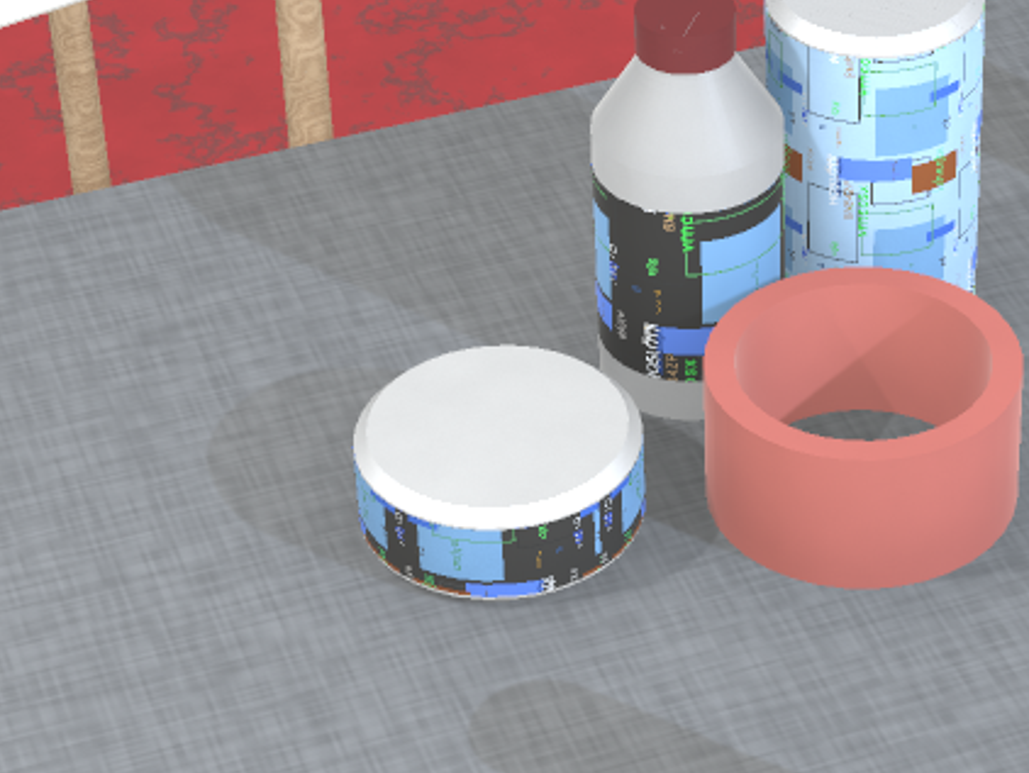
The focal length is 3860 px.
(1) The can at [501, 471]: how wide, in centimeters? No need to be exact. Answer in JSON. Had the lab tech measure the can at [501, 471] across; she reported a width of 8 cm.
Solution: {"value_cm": 8}
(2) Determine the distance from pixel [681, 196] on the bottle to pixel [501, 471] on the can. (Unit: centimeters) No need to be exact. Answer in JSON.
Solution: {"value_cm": 10}
